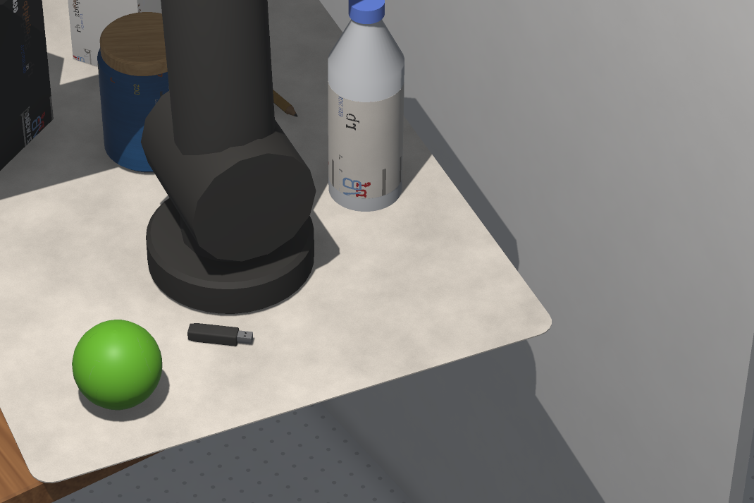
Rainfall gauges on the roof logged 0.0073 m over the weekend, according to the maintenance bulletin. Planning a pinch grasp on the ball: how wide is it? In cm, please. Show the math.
Distance ≈ 190.4 cm
Opposite edges: (76, 384), (157, 344)
Size in pixels = √((157 − 76)² + (384 − 344)²) = 90 px
Focal length ≈ 2450 px
Actual size = distance × size in pixels ÷ focal length = 190.4 × 90 ÷ 2450 = 7.0 cm
